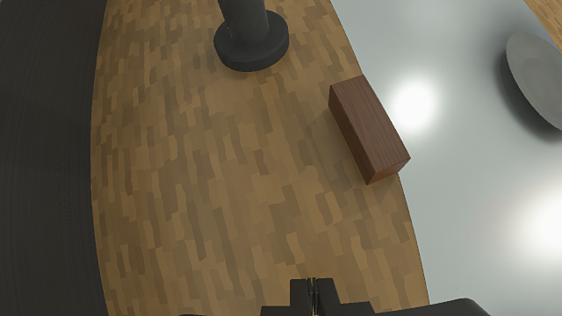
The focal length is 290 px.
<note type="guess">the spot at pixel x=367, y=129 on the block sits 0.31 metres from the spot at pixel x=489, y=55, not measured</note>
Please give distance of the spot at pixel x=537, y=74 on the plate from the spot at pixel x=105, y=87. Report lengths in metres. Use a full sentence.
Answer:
A straight line from the spot at pixel x=537, y=74 on the plate to the spot at pixel x=105, y=87 would be 0.604 metres long.
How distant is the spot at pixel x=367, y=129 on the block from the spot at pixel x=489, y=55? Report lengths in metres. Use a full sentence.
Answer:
Going straight from the spot at pixel x=367, y=129 on the block to the spot at pixel x=489, y=55 covers 0.239 metres.
